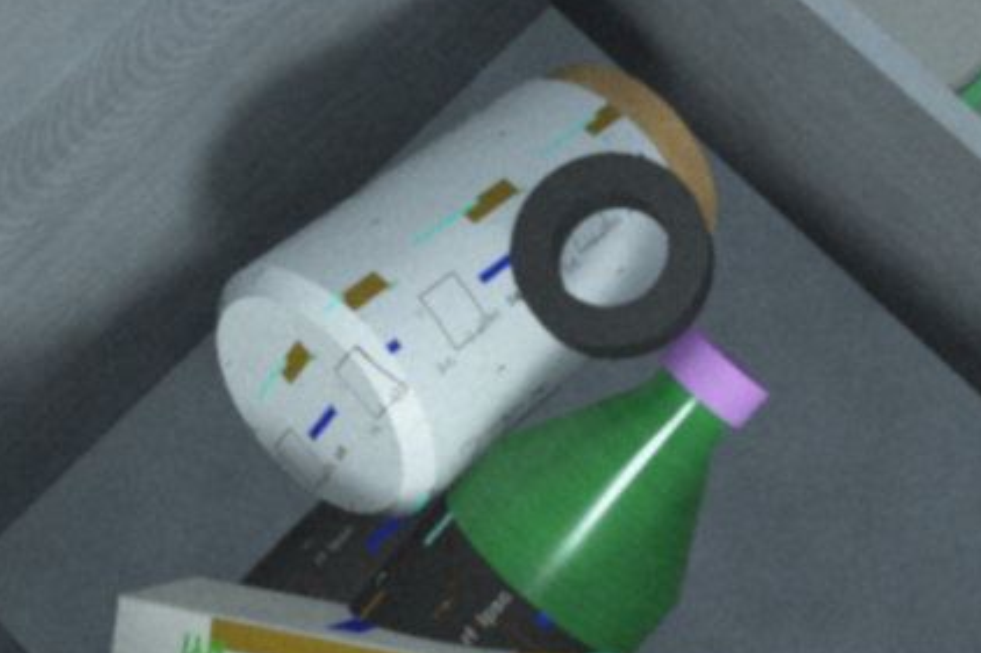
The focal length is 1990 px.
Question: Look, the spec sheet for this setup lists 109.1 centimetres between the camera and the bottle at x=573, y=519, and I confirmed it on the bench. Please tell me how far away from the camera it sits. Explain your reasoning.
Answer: Depth ~ 109.1 cm (as stated)
There's nothing to calculate: the depth is 109.1 cm.
